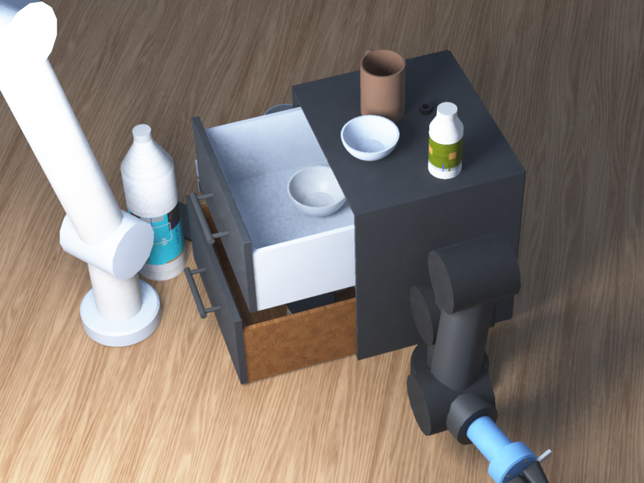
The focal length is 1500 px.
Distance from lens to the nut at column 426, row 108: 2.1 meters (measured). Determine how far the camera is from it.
2.1 meters
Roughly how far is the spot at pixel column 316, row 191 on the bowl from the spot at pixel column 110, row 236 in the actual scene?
0.32 meters
